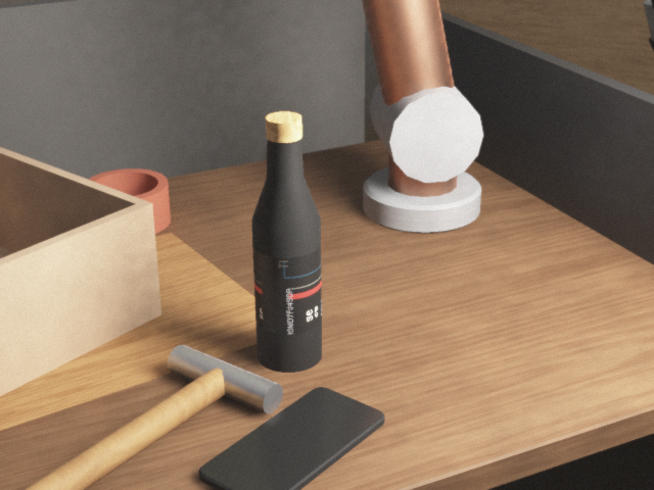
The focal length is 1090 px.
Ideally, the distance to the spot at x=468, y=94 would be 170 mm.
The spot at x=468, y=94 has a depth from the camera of 1435 mm.
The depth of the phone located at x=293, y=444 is 870 mm.
